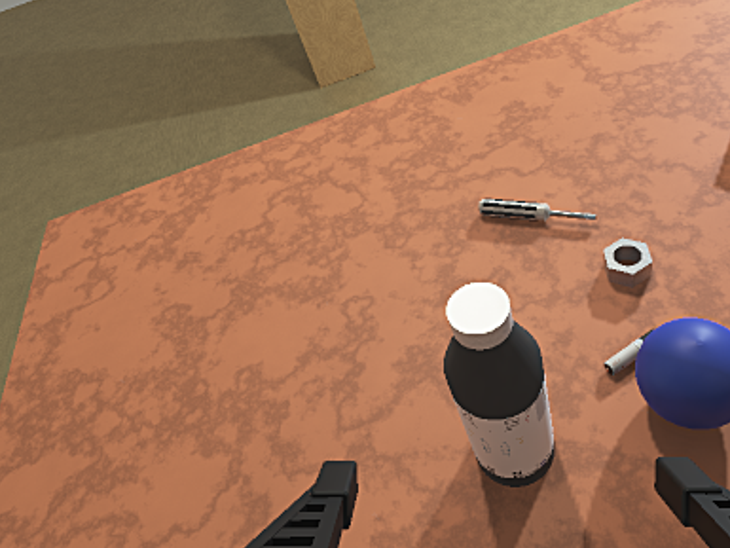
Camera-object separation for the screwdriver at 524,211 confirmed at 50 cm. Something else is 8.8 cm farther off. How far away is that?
58.8 cm
